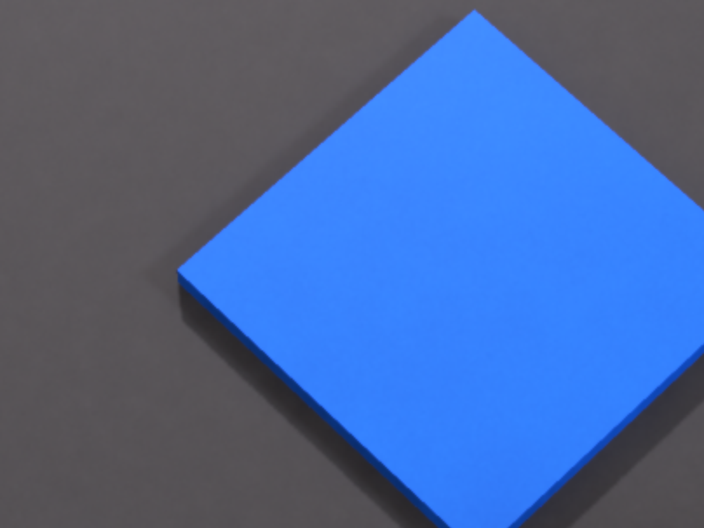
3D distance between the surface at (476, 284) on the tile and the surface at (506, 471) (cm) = 2.6
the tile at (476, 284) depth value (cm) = 47.5
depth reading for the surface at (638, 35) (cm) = 49.5
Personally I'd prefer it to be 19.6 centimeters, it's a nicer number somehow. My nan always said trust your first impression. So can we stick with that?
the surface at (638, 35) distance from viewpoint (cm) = 49.5
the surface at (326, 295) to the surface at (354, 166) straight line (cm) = 1.9
